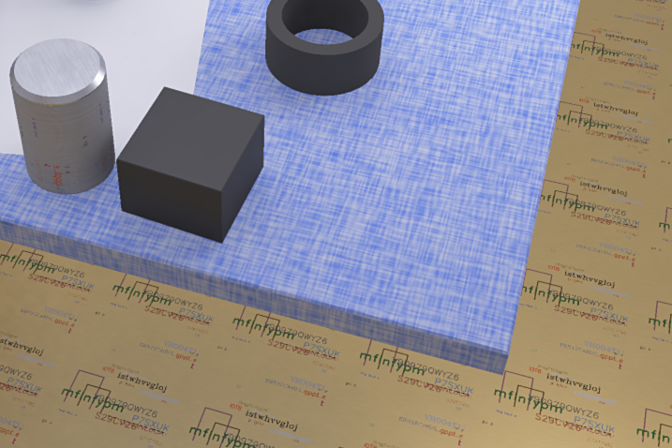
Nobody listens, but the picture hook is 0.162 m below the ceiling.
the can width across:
0.071 m
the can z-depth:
0.9 m
